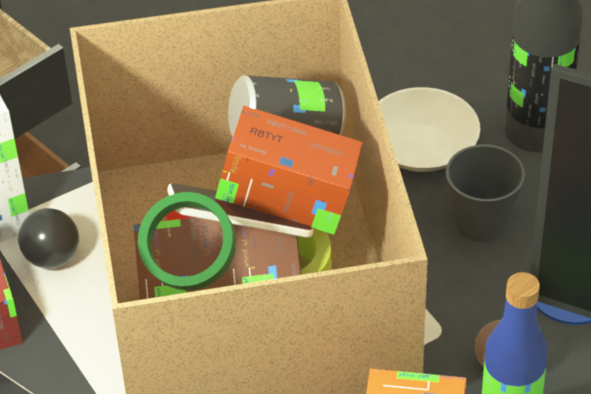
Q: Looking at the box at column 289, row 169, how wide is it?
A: 0.13 m
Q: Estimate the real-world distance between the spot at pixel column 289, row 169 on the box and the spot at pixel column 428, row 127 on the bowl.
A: 0.38 m
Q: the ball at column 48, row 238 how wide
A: 0.07 m
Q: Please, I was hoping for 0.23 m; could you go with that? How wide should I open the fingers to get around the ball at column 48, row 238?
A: 0.07 m
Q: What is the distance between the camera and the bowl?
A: 2.15 m
